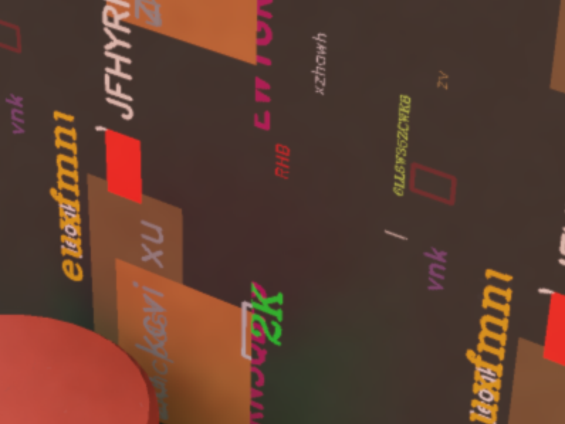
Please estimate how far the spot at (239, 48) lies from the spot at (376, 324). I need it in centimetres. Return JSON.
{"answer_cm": 6.4}
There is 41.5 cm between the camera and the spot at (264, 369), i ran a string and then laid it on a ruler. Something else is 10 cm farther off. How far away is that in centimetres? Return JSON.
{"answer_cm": 51.5}
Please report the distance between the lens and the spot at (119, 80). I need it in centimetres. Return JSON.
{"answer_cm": 39.6}
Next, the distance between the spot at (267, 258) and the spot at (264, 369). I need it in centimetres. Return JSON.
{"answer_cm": 3}
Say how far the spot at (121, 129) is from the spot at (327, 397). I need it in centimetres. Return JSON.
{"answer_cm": 7.3}
